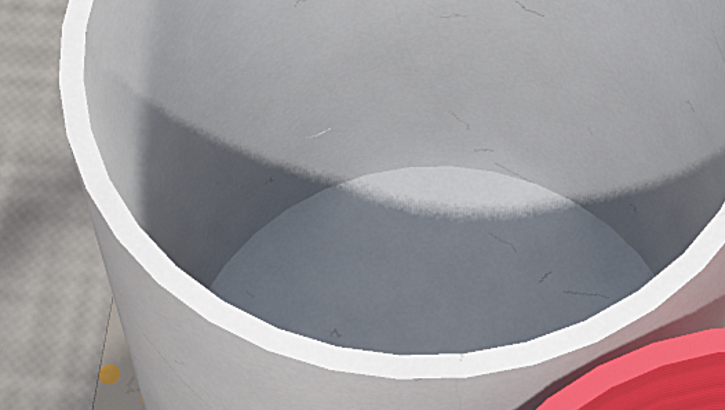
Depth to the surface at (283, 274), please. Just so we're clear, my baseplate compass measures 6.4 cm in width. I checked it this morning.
About 41.2 cm.
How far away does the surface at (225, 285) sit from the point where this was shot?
Roughly 41.1 cm.
